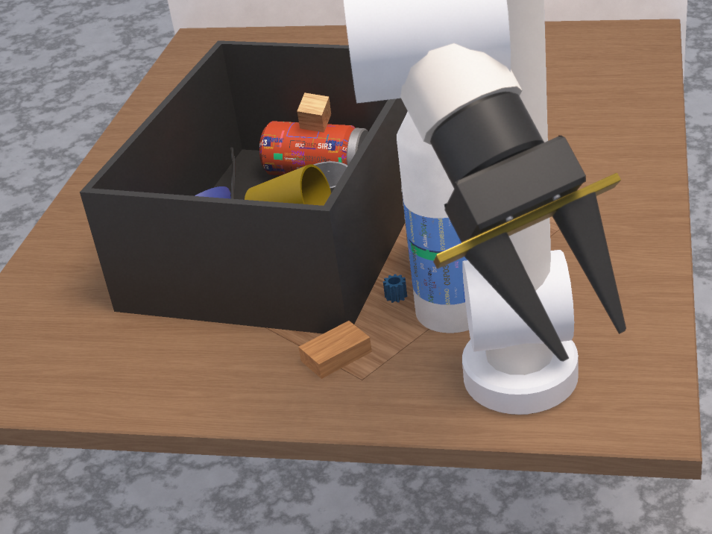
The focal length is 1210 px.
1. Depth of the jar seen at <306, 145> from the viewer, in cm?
Approx. 163 centimeters.
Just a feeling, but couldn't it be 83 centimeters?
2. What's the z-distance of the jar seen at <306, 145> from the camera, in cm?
Approx. 163 centimeters.
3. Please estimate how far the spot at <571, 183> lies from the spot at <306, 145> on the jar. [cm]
Approx. 91 centimeters.
